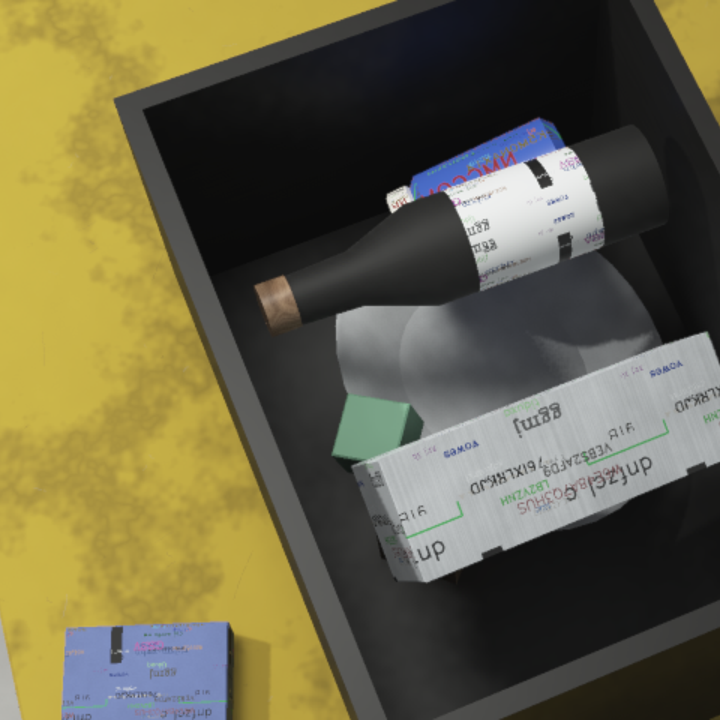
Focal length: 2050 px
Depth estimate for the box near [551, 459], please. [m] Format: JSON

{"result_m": 1.084}

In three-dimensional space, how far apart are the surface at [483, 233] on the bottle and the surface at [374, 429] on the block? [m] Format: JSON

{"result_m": 0.126}

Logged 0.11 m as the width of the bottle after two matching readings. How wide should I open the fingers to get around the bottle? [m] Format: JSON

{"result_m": 0.11}

